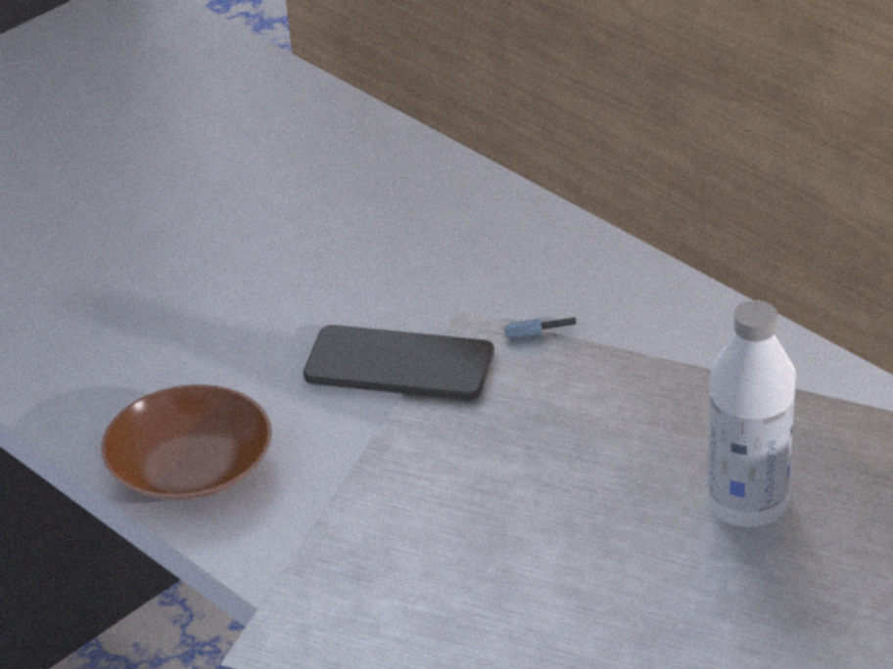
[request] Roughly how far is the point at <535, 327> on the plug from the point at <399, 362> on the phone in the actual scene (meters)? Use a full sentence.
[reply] The Euclidean distance from the point at <535, 327> on the plug to the point at <399, 362> on the phone measures 0.11 m.
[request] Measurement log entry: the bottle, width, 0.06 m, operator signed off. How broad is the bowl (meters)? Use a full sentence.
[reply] The span of the bowl from edge to edge is 0.13 m.
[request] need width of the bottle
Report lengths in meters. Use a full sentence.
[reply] The bottle measures 0.06 m across.
